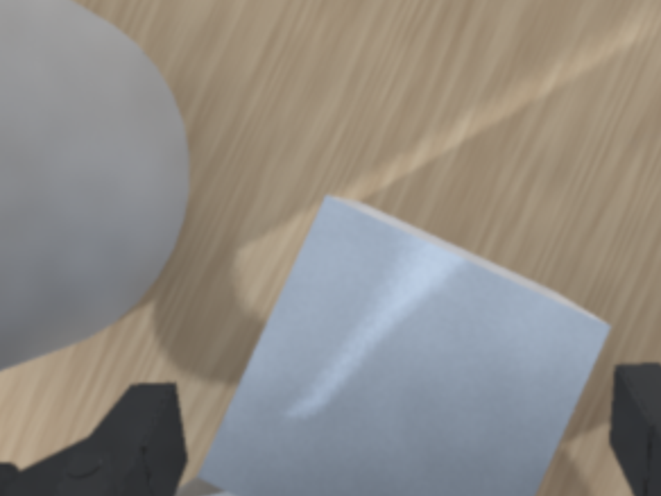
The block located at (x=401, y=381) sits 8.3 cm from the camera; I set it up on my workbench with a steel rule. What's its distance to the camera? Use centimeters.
8.3
